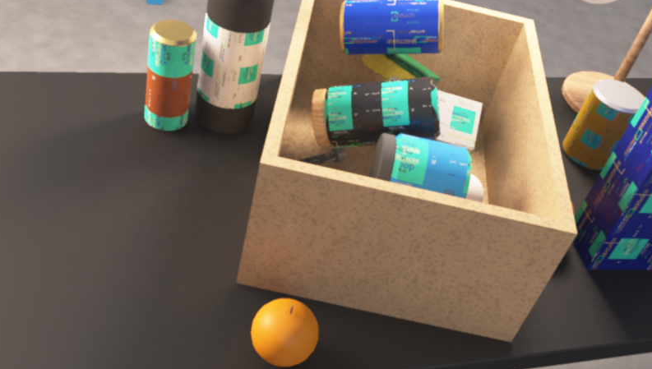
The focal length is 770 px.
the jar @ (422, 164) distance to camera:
80 cm
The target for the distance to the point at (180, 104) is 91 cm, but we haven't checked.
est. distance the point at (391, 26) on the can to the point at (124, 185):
36 cm
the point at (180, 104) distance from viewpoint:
94 cm
